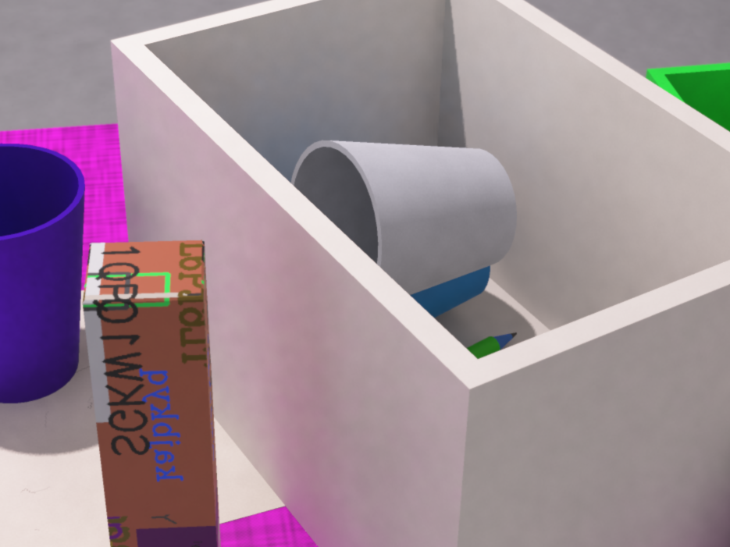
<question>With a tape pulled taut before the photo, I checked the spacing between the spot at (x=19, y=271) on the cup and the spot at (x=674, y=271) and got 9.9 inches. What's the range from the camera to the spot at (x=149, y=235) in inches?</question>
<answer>Around 24.5 inches</answer>
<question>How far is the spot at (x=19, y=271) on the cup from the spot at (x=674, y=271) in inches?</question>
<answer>9.9 inches</answer>
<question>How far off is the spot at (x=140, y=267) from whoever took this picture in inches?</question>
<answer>Around 17.4 inches</answer>
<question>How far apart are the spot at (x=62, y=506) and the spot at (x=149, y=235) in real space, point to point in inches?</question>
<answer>Around 4.6 inches</answer>
